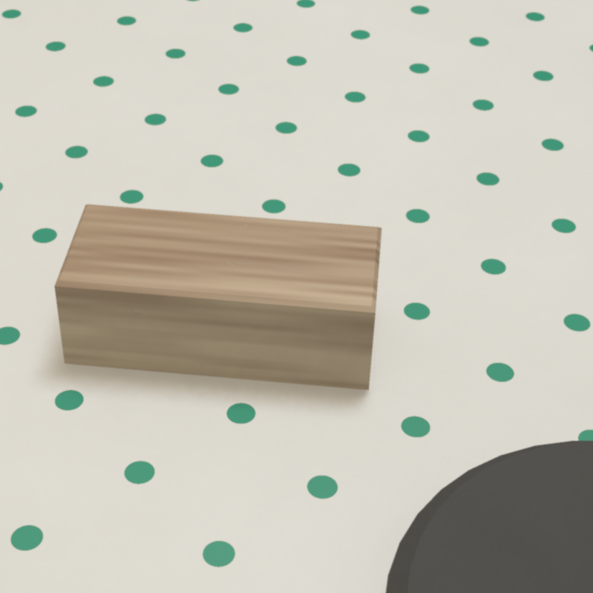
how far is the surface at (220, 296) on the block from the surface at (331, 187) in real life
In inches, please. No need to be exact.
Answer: ~4 inches
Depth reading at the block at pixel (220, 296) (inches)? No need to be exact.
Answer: ~14 inches
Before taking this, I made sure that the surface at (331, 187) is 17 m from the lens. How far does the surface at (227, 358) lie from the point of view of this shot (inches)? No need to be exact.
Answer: ~14 inches
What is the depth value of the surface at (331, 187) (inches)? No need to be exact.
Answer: About 17 inches, going by the photo. Is 17 m a typo?
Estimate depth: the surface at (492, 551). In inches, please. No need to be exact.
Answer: ~12 inches
